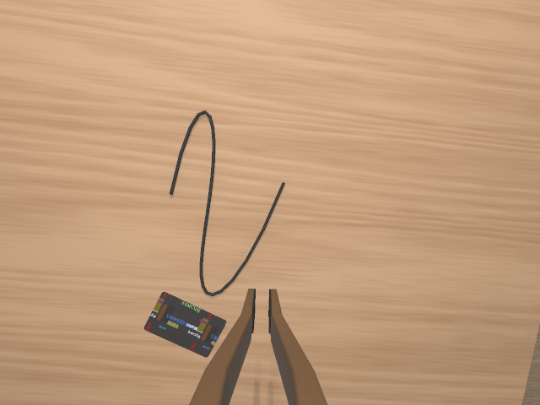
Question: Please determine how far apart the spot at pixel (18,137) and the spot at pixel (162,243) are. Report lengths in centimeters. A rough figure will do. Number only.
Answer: 19

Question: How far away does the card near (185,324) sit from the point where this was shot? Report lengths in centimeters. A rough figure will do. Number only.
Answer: 27

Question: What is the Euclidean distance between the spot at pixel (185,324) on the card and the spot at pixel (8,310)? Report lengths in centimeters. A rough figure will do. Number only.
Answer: 20

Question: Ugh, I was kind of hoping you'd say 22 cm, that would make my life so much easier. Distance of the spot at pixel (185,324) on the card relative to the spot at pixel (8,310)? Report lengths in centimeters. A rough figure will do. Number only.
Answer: 20

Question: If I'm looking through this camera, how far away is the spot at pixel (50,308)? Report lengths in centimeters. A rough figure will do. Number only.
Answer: 26

